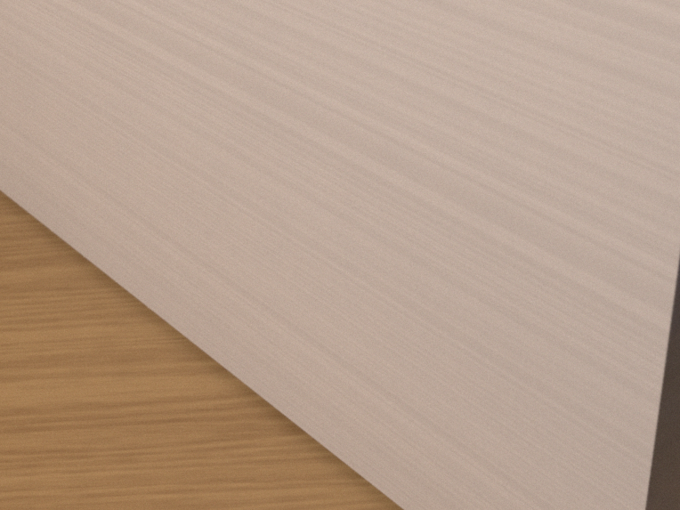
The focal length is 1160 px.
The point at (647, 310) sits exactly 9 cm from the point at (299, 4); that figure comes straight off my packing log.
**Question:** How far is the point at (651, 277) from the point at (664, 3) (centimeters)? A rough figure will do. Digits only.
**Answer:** 5

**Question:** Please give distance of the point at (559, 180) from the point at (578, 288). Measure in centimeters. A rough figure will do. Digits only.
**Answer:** 2

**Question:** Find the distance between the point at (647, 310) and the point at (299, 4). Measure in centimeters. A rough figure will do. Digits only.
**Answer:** 9

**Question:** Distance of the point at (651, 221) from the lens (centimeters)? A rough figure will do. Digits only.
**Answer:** 18

